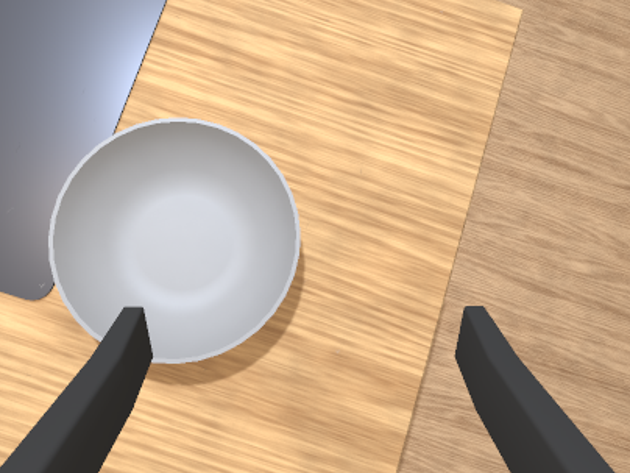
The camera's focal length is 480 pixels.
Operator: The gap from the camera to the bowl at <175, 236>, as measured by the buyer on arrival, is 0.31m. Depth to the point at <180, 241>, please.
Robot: The depth is 0.31m.
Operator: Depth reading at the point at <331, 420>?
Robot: 0.31m.
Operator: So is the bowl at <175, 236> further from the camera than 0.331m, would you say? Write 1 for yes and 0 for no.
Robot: 0
